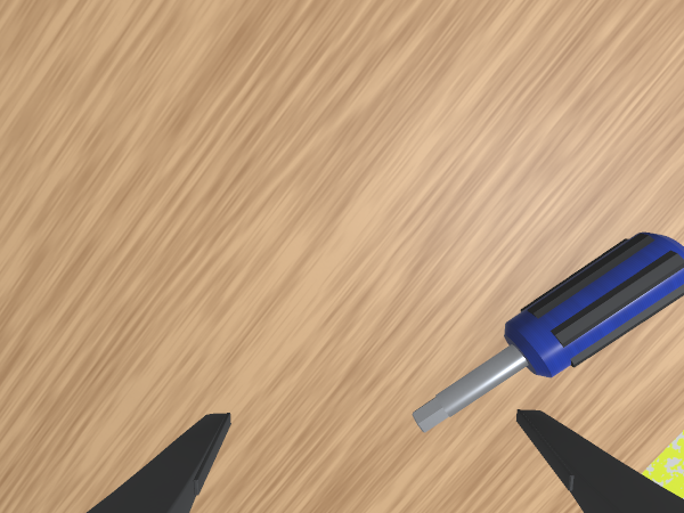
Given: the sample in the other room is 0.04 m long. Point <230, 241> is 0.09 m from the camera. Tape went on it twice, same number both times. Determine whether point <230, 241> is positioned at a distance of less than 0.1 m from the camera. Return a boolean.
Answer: true
